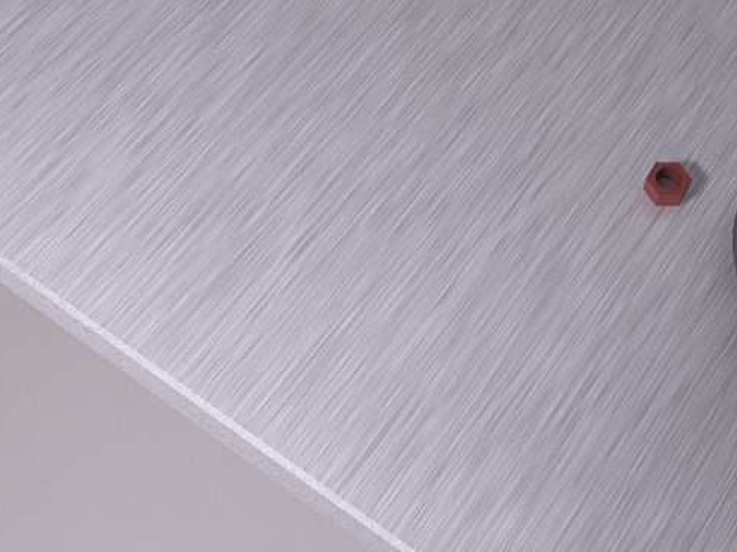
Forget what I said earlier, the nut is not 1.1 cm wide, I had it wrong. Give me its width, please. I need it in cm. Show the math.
Depth ≈ 38.7 cm
Edge pixels: (648, 173), (684, 193)
Size in the image = √((684 − 648)² + (193 − 173)²) = 41 px
Focal length ≈ 1200 px
Actual size = depth × size in the image ÷ focal length = 38.7 × 41 ÷ 1200 = 1.3 cm
